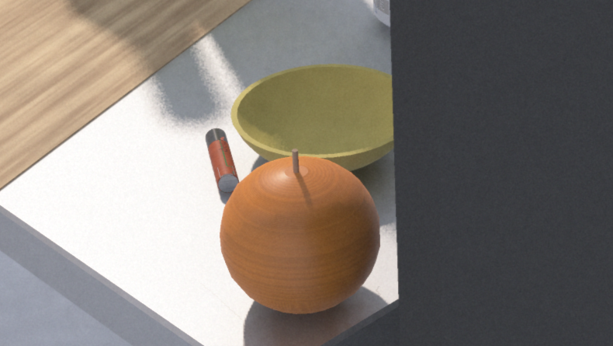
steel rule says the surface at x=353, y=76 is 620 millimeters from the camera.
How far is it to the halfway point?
310 millimeters
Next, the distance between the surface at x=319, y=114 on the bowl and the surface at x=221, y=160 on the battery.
about 49 millimeters
